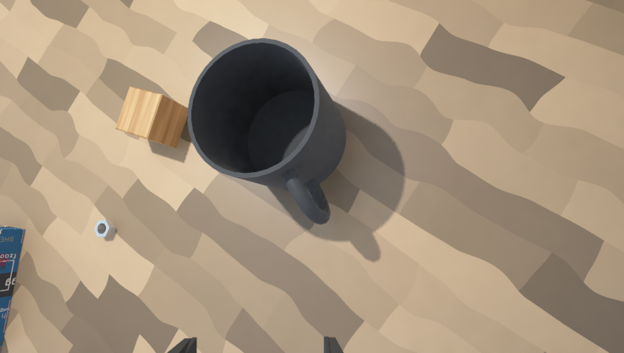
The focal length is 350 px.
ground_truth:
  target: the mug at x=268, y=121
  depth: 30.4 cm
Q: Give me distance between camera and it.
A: 30.4 cm
